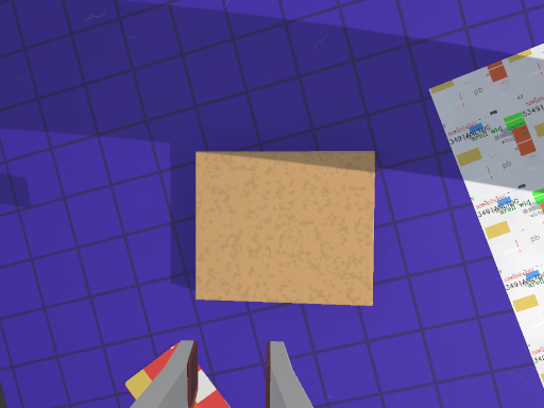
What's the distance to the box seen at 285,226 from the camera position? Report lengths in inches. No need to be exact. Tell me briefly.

11 inches from the camera.

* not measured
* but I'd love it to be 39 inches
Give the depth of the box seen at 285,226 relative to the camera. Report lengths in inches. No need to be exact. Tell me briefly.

Depth: 11 inches.

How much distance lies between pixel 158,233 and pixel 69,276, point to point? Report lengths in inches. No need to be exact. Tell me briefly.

I'd say 3 inches.

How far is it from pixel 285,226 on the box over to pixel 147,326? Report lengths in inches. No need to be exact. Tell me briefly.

Approximately 5 inches.

